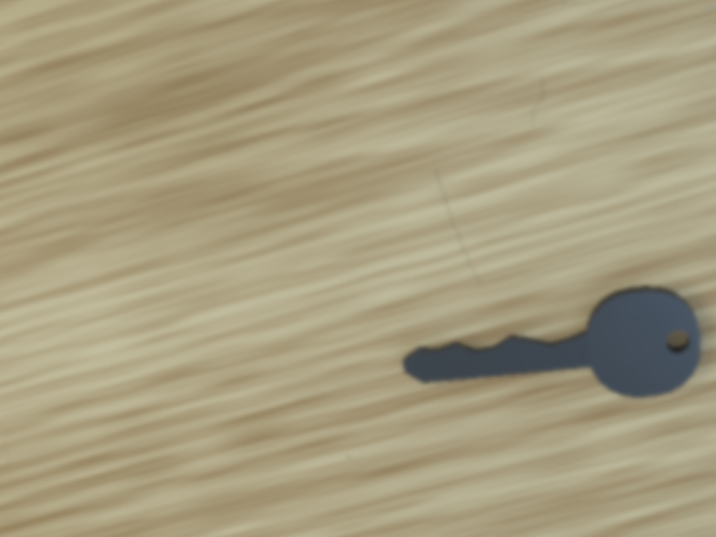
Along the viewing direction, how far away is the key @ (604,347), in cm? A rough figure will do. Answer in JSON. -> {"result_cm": 19}
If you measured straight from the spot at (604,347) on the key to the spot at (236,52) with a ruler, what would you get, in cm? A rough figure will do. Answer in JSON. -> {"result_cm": 8}
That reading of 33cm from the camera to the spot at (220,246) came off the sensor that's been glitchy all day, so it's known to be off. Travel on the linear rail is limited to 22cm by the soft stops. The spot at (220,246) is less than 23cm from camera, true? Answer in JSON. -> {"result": true}
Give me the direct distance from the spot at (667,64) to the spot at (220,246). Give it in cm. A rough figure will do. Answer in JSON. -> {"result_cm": 8}
